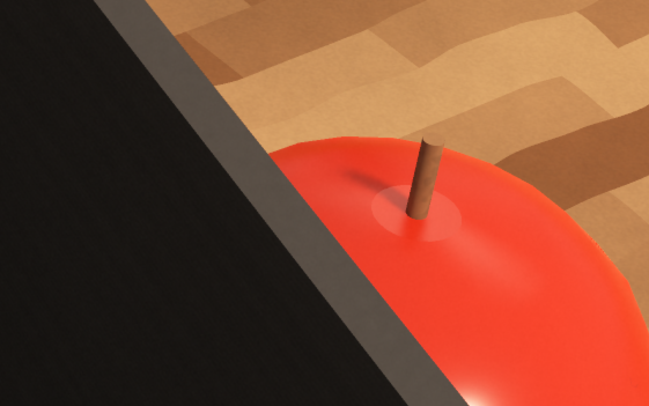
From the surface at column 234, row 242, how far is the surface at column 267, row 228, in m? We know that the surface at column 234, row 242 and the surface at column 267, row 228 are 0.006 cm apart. 0.006 cm can't be right. It looks like about 0.006 m.
